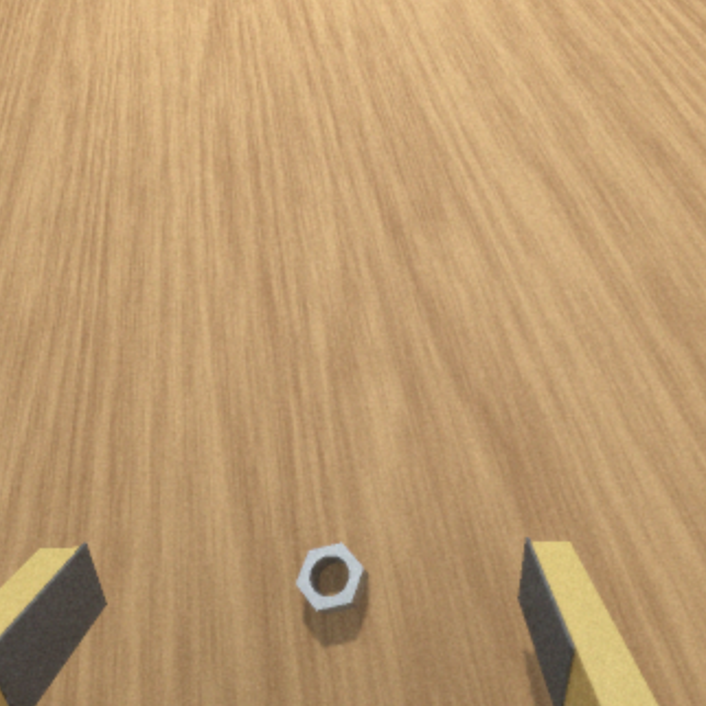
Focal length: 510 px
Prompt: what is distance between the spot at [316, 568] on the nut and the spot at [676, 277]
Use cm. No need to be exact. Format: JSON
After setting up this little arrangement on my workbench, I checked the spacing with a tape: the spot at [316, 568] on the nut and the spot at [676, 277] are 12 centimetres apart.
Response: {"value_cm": 12}

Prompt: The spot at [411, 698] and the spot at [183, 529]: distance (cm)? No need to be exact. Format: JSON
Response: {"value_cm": 7}

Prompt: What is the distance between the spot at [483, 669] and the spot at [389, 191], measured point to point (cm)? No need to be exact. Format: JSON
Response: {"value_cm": 15}

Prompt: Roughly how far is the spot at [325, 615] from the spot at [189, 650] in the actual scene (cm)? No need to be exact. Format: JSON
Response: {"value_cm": 3}

